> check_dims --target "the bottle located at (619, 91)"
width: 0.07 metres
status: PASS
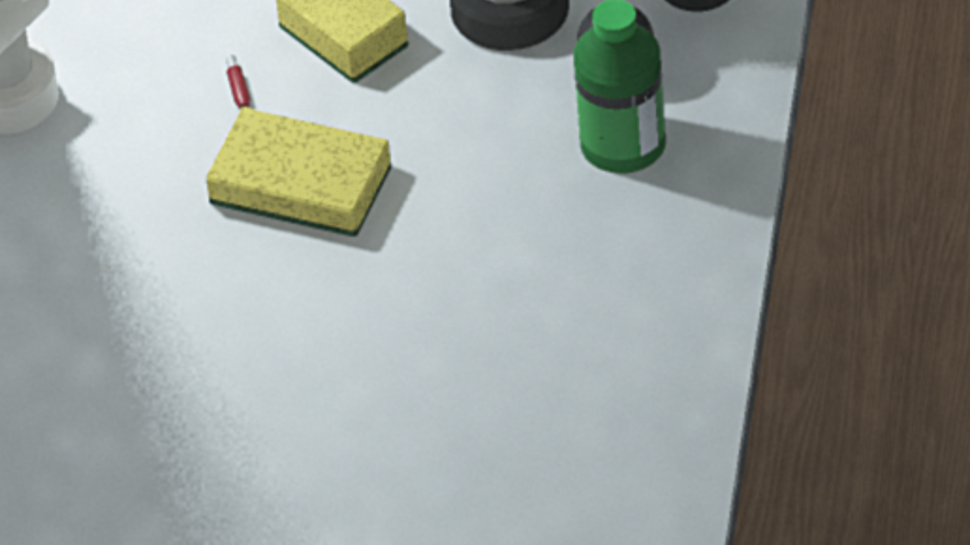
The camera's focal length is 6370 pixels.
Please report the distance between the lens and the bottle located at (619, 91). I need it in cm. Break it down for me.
Physical size ~ 7.0 cm (as stated)
Opposite edges: (575, 89), (663, 84)
Apparent size = sqrt((663 - 575)**2 + (89 - 84)**2) = 88 px
Depth = focal length * physical size / apparent size = 6370 * 7.0 / 88 = 506.7 cm
